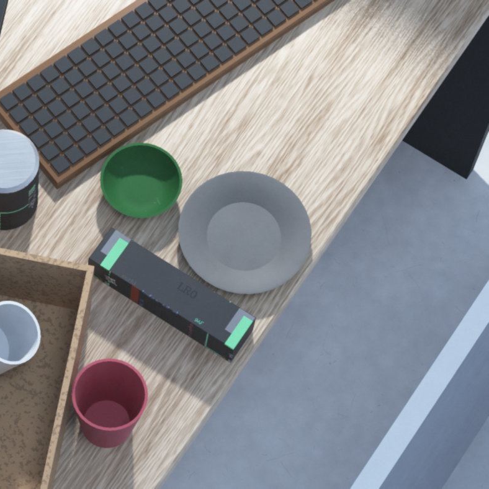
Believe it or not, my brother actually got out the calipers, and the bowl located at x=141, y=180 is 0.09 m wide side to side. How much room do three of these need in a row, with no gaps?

0.27 m

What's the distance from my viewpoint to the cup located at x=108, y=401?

around 2.82 m

